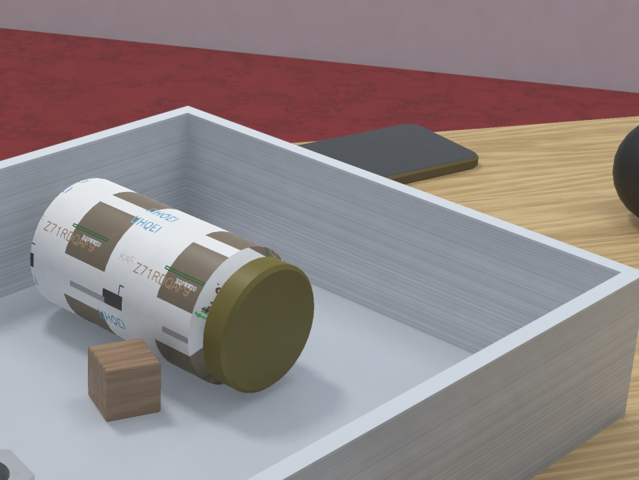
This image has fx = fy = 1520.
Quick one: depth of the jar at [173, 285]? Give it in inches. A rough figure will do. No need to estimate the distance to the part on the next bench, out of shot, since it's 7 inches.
27 inches
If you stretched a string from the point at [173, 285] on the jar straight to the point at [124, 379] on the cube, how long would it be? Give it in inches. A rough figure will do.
2 inches
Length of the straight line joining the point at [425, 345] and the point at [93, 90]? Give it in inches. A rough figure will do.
132 inches
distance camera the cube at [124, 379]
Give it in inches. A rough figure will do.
27 inches
